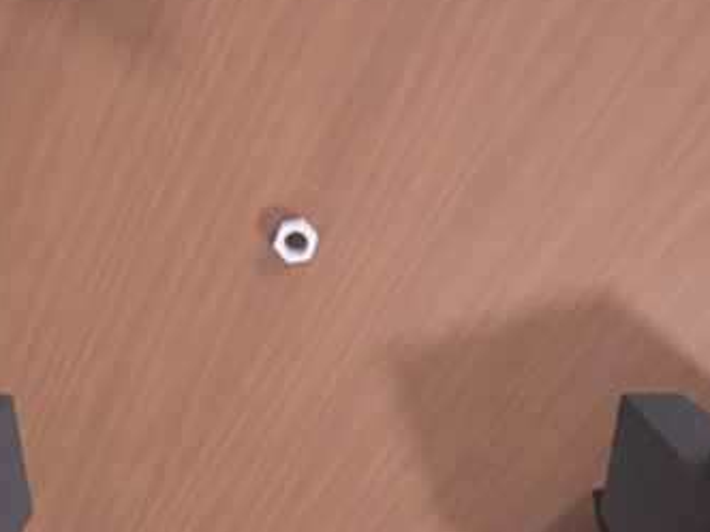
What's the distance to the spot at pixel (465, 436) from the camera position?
I'd say 19.8 cm.
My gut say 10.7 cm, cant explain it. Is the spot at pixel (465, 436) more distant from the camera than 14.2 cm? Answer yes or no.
yes
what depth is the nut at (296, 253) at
It's roughly 17 cm from the lens.
